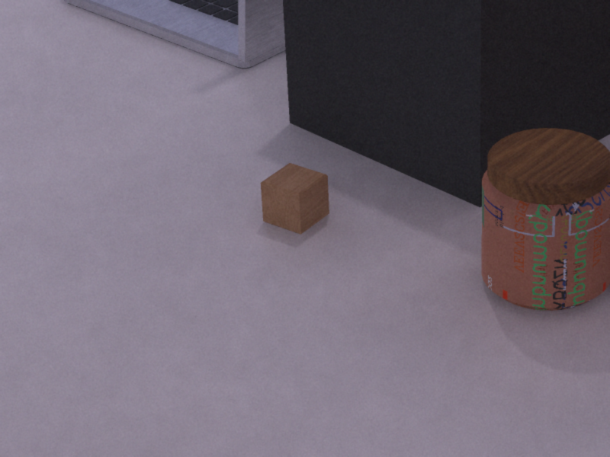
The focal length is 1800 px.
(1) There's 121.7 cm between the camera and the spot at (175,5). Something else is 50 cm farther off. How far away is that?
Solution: 171.7 cm.
